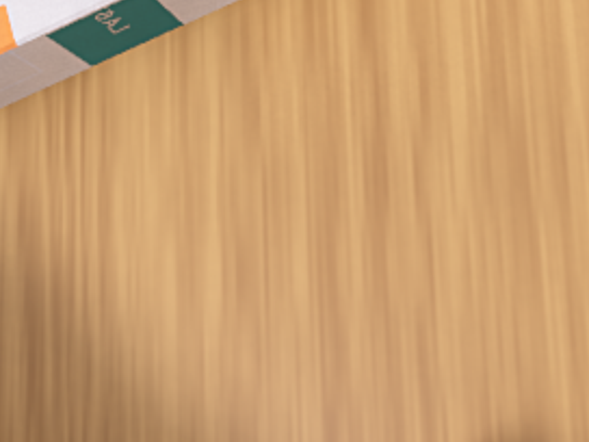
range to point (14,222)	22.8 centimeters
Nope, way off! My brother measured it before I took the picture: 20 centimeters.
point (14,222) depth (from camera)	20 centimeters
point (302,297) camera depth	17.7 centimeters
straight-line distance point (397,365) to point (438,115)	4.6 centimeters
